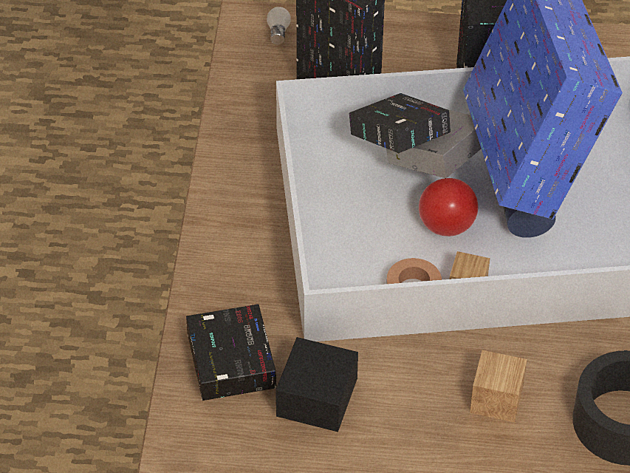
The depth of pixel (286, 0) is 3.66 meters.
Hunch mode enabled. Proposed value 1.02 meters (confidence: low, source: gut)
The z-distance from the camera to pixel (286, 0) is 3.66 meters.
